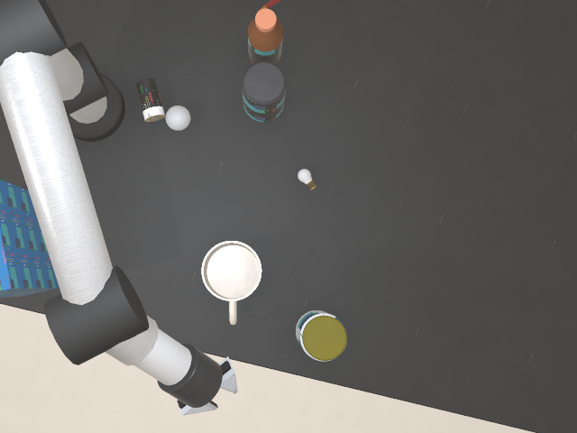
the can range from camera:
106.1cm.
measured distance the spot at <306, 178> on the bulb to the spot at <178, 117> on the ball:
22.3cm.
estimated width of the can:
6.2cm.
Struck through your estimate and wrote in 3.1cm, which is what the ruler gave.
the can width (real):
3.1cm.
